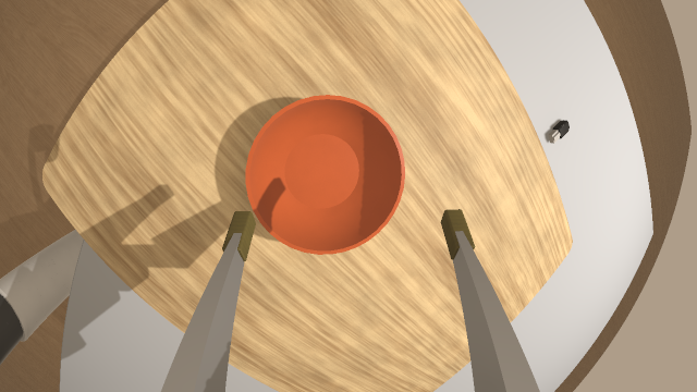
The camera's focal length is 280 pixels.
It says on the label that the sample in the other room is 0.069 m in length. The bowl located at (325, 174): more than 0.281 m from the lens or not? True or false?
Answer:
False
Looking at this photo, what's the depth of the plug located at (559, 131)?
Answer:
Around 0.271 m
